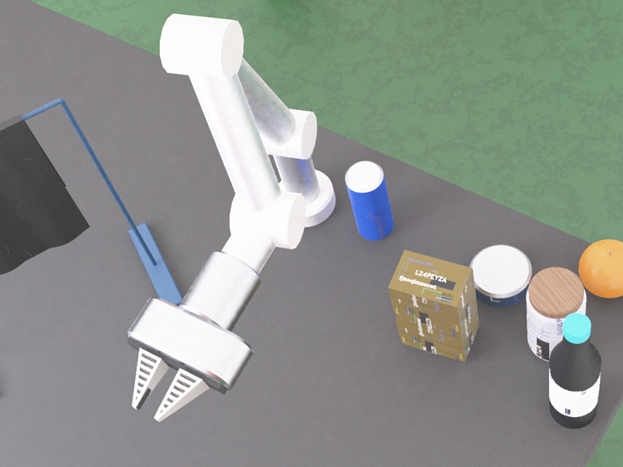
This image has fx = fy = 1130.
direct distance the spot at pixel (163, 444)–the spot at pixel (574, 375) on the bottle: 0.6 m
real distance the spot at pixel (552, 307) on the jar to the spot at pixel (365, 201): 0.3 m
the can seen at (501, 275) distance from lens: 1.5 m
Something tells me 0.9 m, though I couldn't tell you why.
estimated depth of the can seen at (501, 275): 1.5 m
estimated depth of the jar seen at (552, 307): 1.4 m
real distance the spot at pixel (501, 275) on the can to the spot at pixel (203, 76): 0.5 m
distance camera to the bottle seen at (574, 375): 1.3 m
